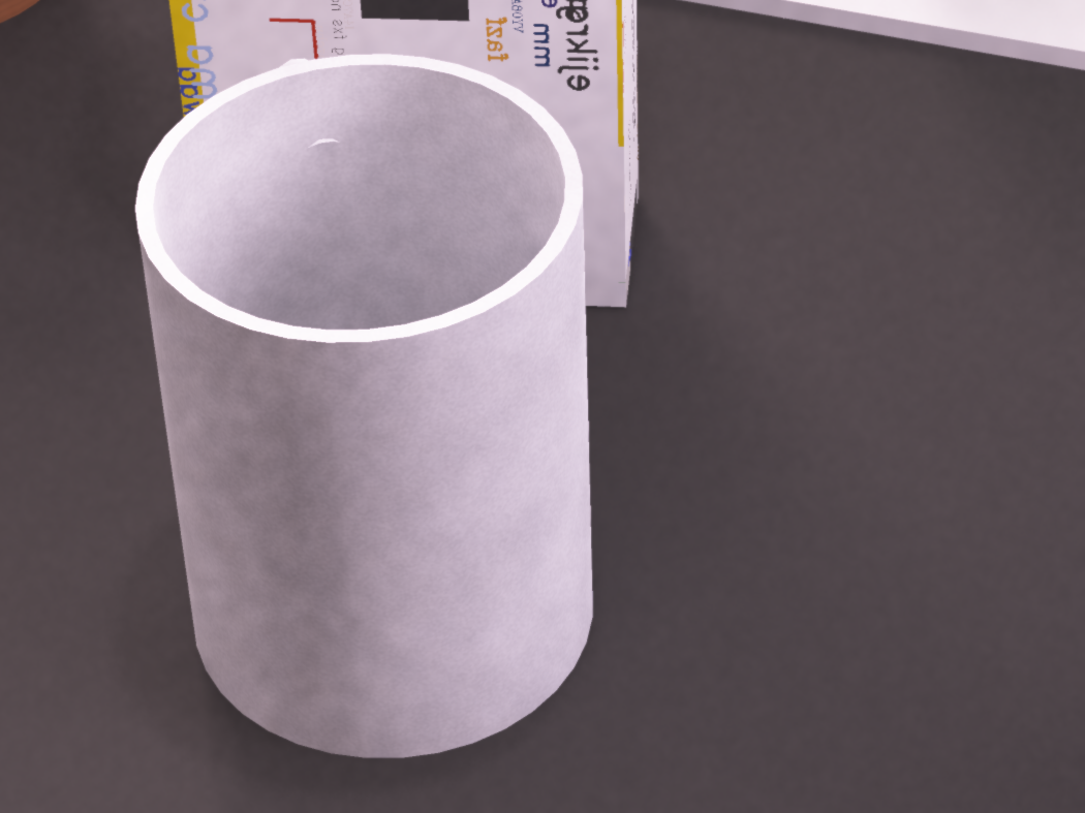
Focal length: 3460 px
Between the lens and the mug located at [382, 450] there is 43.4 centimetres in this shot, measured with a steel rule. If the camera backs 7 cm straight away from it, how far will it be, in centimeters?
That comes to 50.4 cm.
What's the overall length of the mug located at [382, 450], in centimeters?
It's 9.6 cm long.
